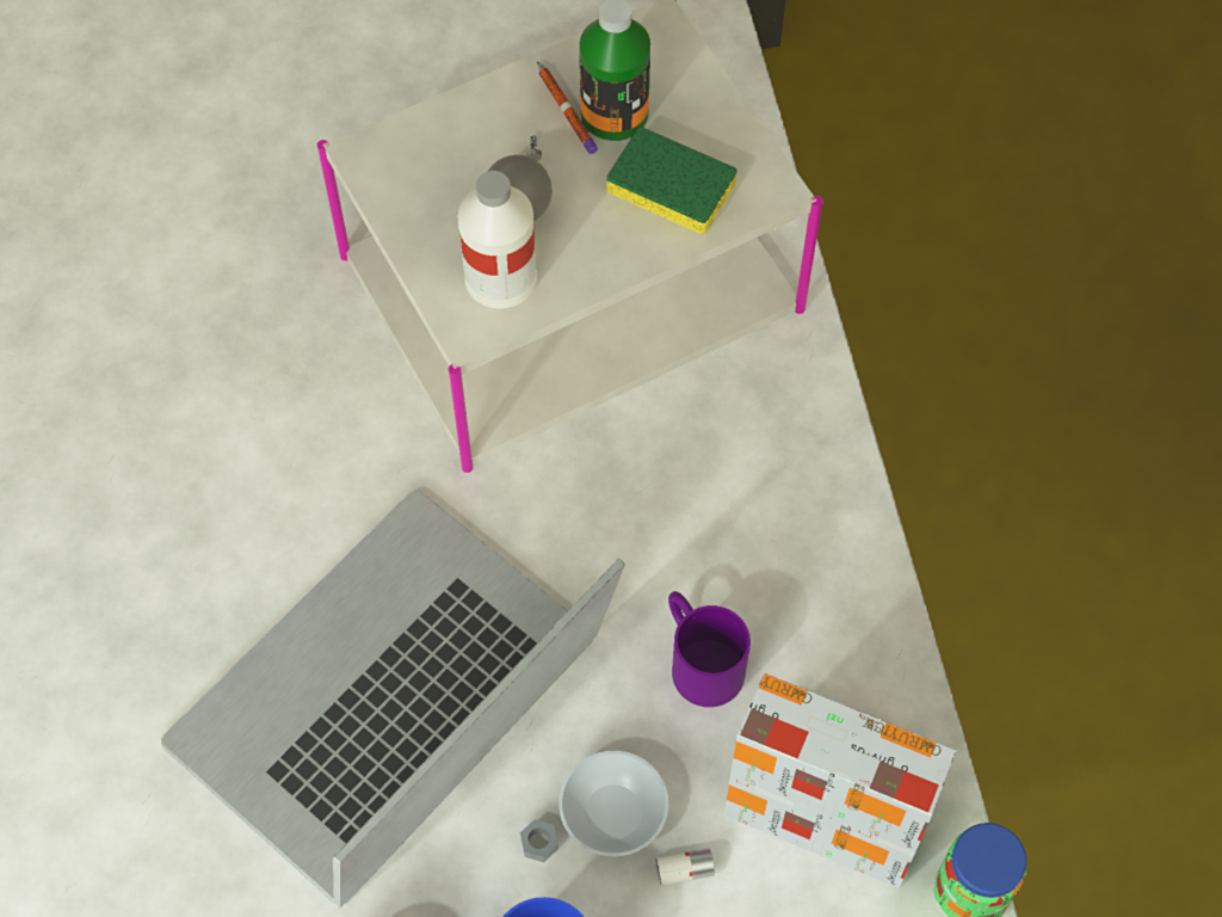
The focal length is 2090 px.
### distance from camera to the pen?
2.06m

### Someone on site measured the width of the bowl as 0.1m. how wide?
0.1m

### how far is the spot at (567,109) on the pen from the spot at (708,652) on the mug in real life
0.55m

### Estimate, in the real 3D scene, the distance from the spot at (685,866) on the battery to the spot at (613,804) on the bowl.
0.09m

